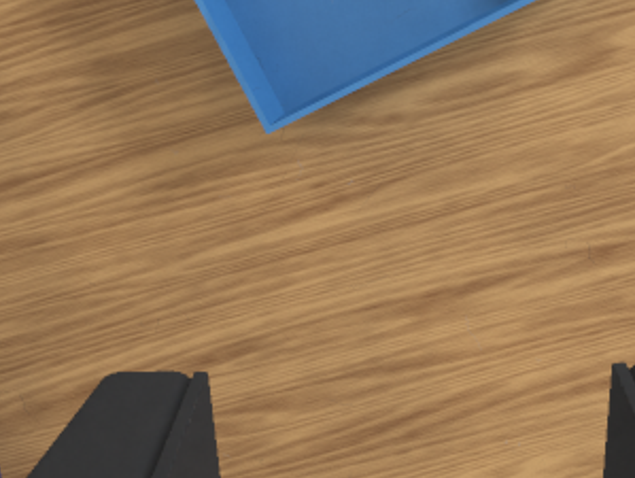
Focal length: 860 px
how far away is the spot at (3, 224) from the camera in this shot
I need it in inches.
14.6 inches.
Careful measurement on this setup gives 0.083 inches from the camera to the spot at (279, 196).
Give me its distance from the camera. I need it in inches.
I think there's been a mix-up: it looks like 14 inches, not 0.083 inches.
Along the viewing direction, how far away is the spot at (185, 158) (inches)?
14 inches.
